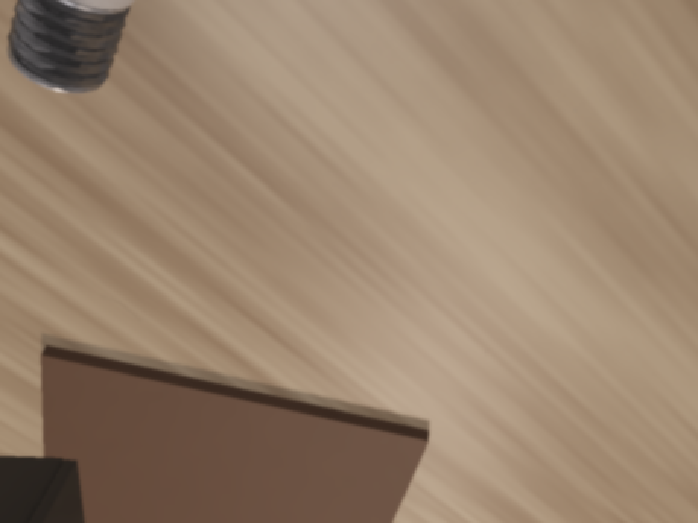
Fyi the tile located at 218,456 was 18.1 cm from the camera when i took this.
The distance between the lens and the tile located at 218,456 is 18.1 cm.
